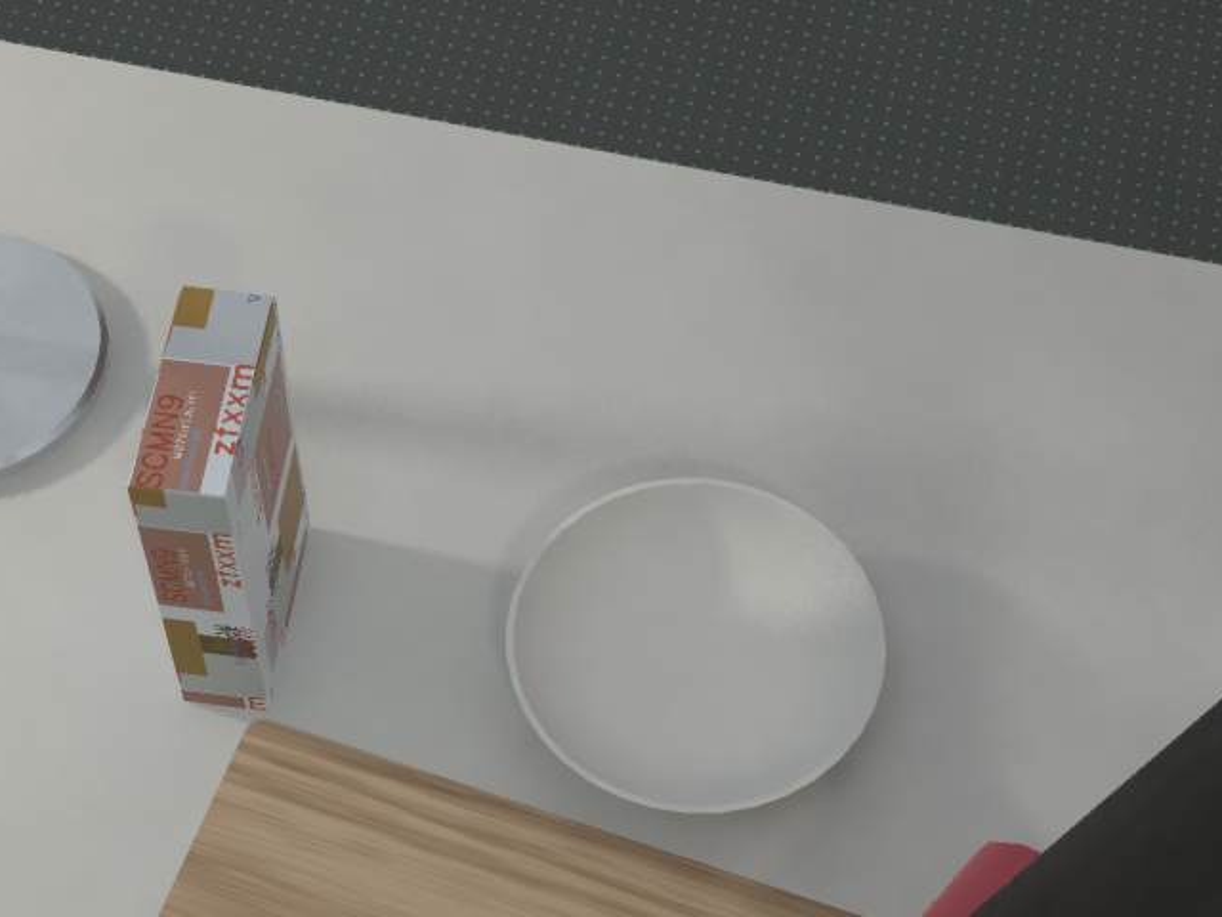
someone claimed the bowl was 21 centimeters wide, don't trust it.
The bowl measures 16 centimeters across.
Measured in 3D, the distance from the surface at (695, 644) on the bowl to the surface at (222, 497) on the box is 25 centimeters.
